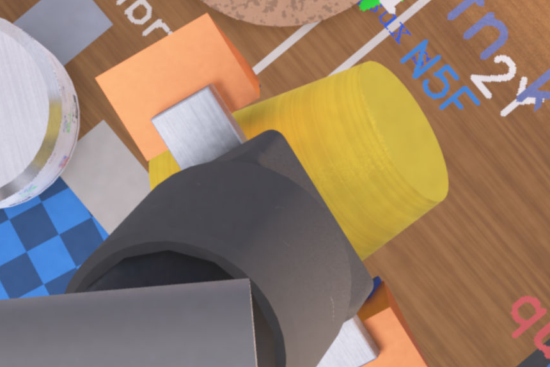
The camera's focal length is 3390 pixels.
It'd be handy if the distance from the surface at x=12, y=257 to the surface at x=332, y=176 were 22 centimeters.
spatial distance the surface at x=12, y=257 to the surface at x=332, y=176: 19.4 centimeters
